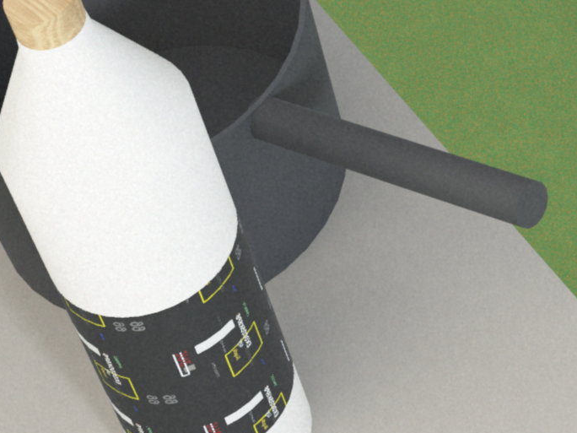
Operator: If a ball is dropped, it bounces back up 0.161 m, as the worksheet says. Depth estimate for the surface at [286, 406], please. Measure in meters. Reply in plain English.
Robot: Seen from the camera, the surface at [286, 406] lies at a depth of 1.181 m.
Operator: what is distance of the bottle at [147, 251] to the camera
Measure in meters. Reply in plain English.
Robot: The bottle at [147, 251] is at a depth of 1.054 m.
